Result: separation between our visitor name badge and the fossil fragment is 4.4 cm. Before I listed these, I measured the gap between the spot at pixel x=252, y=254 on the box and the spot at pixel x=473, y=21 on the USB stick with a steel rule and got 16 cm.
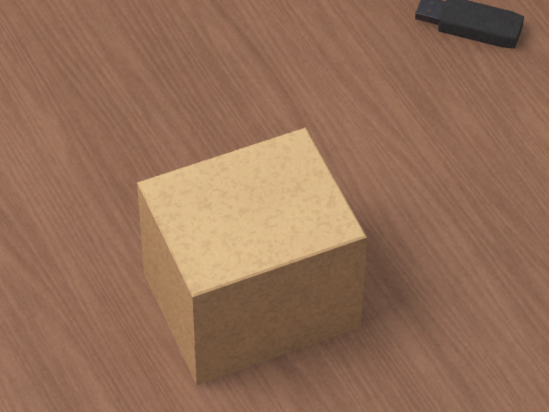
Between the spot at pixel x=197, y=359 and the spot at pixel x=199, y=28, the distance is 15.1 cm.
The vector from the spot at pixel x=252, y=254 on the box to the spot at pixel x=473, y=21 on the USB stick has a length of 16 cm.
